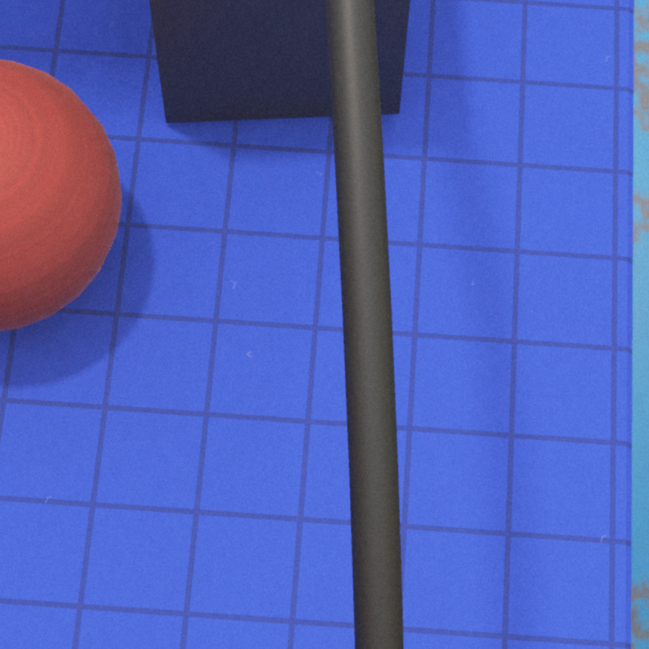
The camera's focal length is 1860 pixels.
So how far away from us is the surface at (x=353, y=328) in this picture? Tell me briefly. Estimated at 34.5 cm.
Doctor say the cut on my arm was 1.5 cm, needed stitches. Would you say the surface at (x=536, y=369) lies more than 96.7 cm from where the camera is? no
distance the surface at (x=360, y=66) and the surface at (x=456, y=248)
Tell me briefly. Approximately 24.7 cm.
